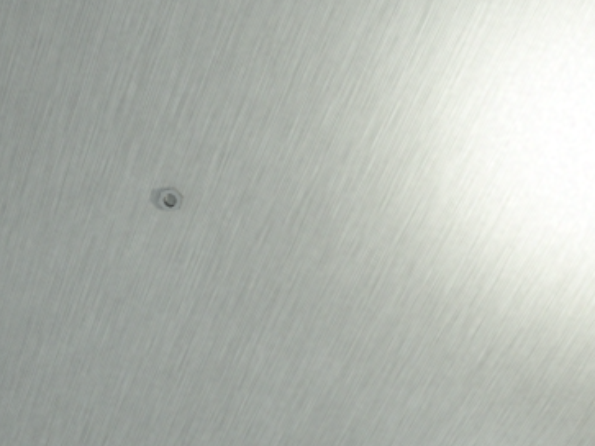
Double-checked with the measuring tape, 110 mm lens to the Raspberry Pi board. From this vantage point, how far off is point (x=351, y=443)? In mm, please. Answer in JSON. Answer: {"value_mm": 389}
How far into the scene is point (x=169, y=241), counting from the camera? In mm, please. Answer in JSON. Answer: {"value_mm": 357}
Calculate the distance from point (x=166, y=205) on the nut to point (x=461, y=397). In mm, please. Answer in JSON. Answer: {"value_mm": 240}
